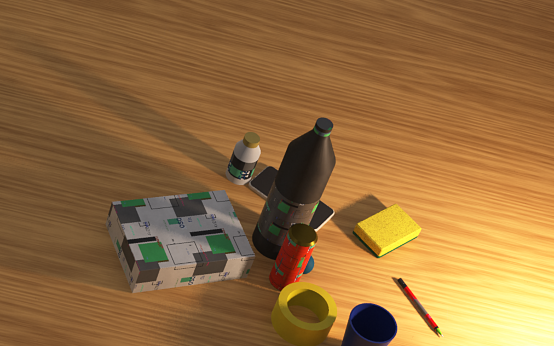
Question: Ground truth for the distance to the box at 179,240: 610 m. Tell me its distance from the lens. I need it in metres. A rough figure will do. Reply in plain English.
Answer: About 2.5 m, going by the photo. Is 610 m a typo?

